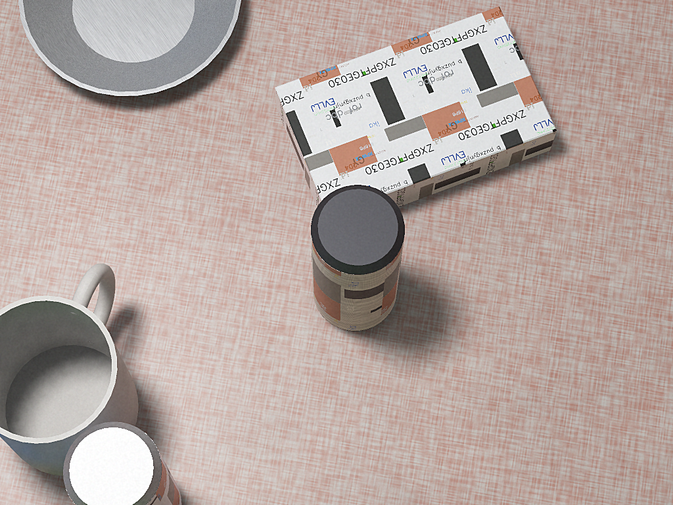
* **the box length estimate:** 6.2 inches
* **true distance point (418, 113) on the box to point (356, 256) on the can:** 6.4 inches
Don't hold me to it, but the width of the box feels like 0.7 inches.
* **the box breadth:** 3.9 inches
